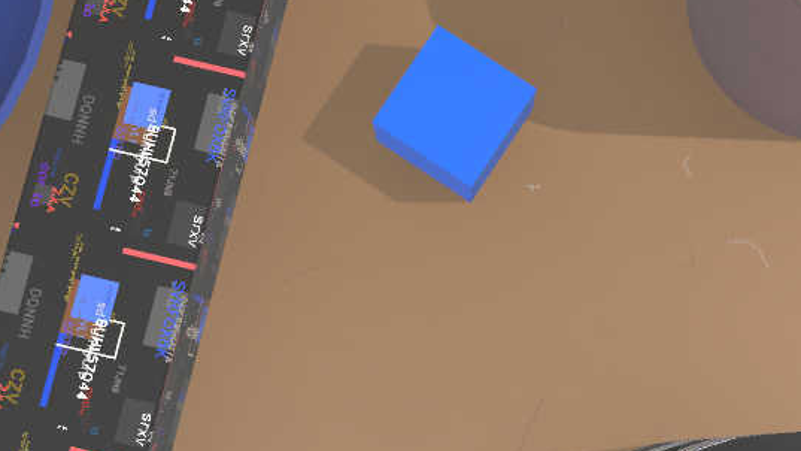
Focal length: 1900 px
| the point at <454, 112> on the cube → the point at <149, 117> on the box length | 0.078 meters |
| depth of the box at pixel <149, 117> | 0.482 meters |
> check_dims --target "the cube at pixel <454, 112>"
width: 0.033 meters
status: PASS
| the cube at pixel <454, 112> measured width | 0.033 meters |
